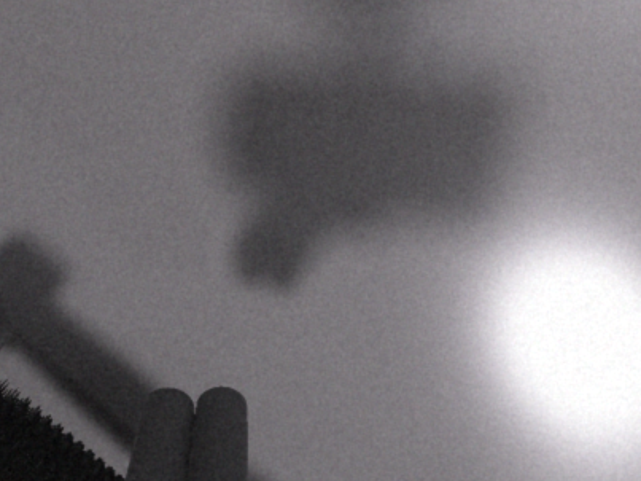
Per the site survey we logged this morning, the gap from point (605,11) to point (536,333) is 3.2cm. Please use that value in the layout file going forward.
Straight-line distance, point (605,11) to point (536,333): 3.2cm.
